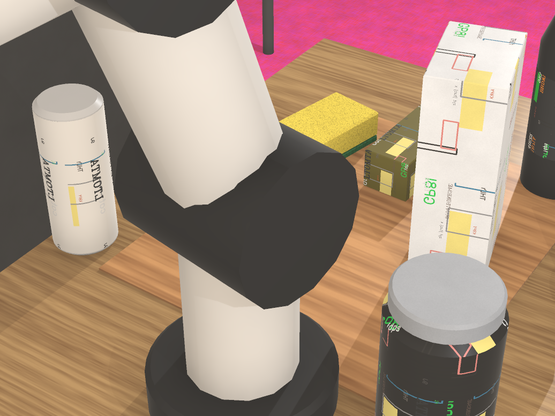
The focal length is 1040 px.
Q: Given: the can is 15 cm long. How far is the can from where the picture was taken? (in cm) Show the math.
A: True span ≈ 15.0 cm (your figure)
Edges: (65, 84), (85, 255)
Apparent span = √((85 − 65)² + (255 − 84)²) = 172 px
Distance from the camera = focal length × true span ÷ apparent span = 1040 × 15.0 ÷ 172 = 90.7 cm
